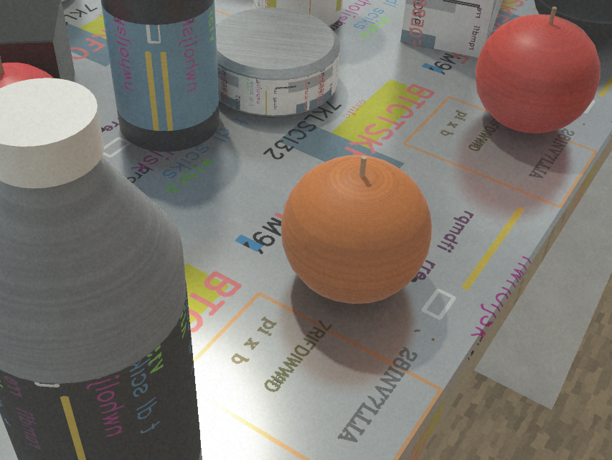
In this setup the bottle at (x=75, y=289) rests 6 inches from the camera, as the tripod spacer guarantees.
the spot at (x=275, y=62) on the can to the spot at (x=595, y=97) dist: 6 inches
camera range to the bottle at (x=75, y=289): 6 inches
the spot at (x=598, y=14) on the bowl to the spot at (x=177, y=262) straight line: 14 inches
